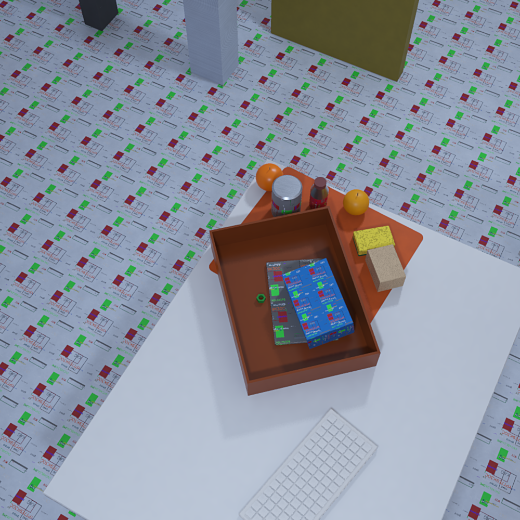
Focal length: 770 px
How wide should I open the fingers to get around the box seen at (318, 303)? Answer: 0.11 m
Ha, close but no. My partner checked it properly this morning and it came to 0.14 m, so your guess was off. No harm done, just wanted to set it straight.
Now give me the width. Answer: 0.14 m
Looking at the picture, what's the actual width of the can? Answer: 0.09 m
